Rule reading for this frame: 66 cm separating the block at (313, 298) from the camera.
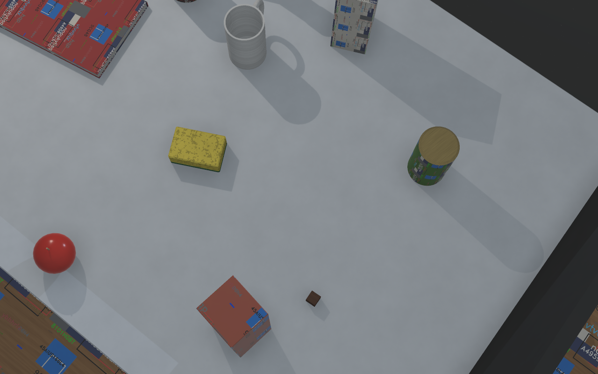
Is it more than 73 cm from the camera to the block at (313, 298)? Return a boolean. false
